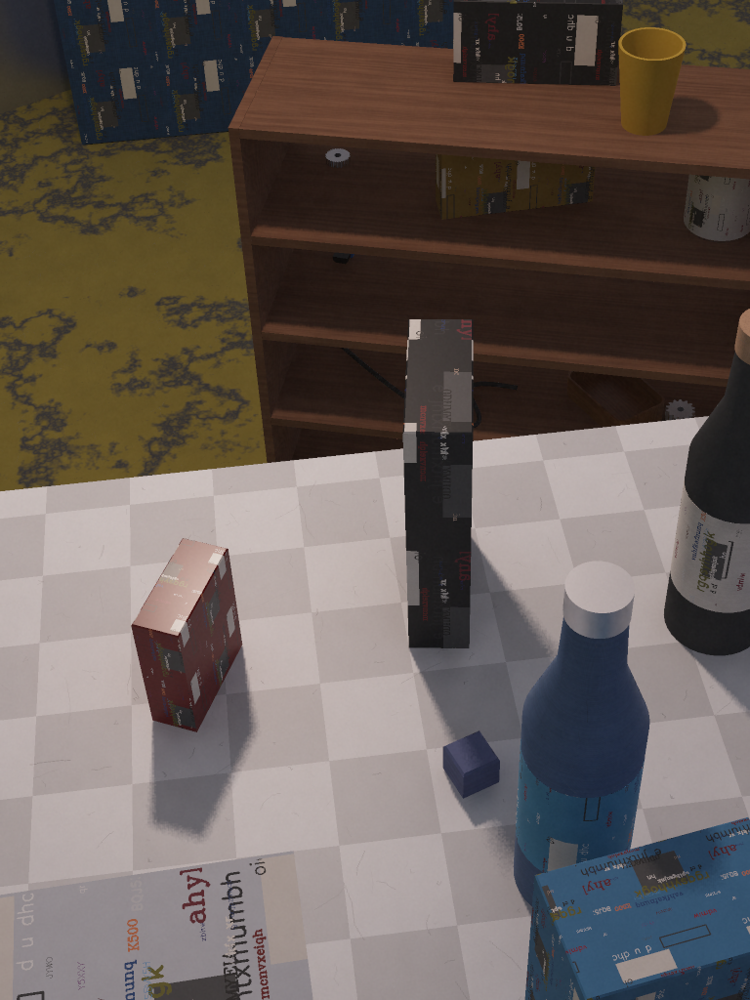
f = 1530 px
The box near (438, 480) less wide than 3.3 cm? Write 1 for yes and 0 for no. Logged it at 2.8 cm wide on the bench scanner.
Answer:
1
